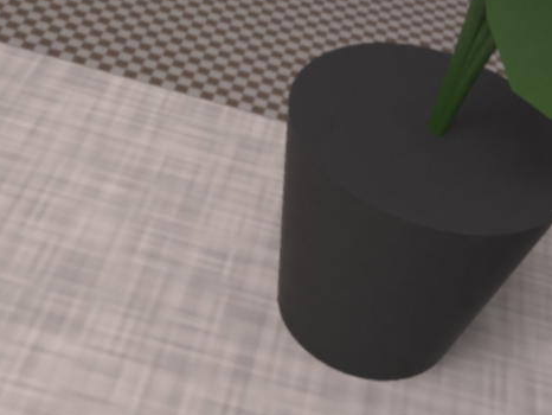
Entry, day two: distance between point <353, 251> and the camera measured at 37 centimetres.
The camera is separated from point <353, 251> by 37 centimetres.
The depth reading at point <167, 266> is 45 centimetres.
